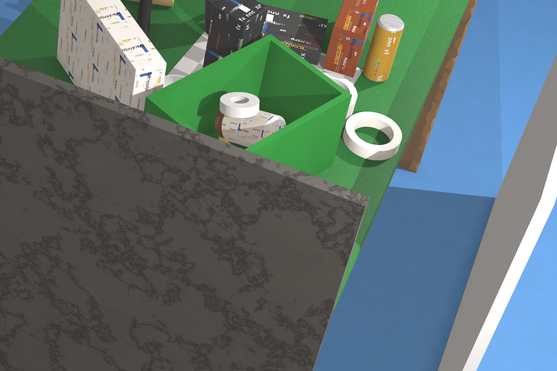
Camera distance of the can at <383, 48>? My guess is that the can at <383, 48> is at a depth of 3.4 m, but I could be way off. Around 2.5 m.
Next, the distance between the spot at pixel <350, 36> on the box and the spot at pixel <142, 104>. It comes to 0.5 m.
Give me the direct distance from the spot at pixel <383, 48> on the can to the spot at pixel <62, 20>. They're about 0.6 m apart.
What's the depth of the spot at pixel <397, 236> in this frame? I'd say 3.2 m.
